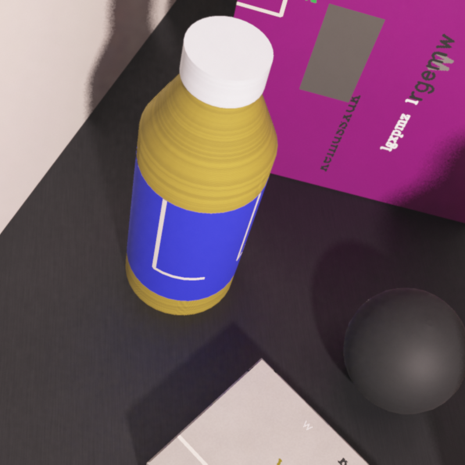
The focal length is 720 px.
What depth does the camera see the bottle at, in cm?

25.8 cm

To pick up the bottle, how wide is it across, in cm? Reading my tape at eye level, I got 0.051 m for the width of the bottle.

5.1 cm

